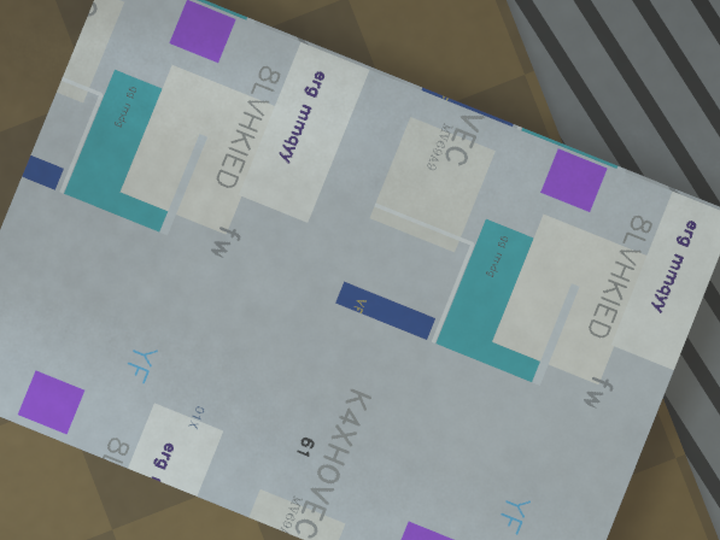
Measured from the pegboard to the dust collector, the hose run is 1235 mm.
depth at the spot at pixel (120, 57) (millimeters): 447
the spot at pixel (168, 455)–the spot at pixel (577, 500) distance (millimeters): 112
